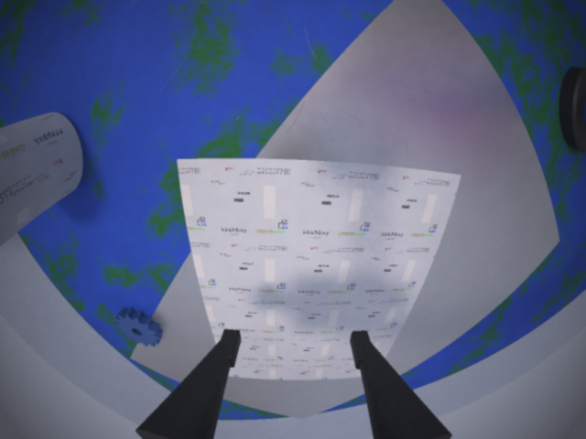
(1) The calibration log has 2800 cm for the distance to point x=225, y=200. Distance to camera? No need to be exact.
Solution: It looks closer to 17 cm, so I'd double-check that 2800 cm.
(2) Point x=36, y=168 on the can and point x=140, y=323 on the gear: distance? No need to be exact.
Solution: 19 cm
